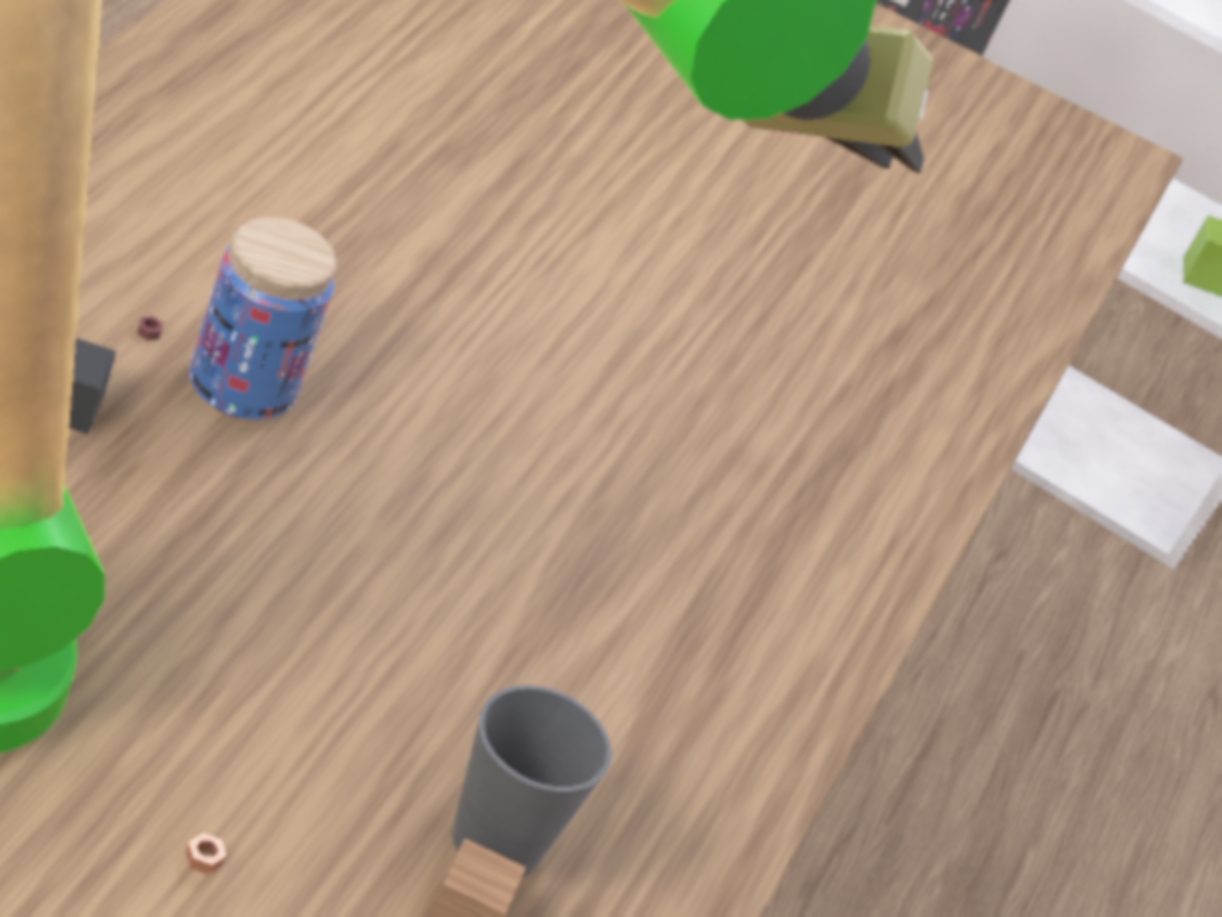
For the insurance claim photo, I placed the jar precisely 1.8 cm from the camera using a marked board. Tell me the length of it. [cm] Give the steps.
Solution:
1.8 cm can't be right, so I'll go by the picture.
Depth ≈ 182.2 cm
Endpoints: (230, 415), (295, 221)
Apparent size = √((295 − 230)² + (415 − 221)²) = 205 px
Focal length ≈ 2730 px
Physical size = depth × apparent size ÷ focal length = 182.2 × 205 ÷ 2730 = 13.7 cm
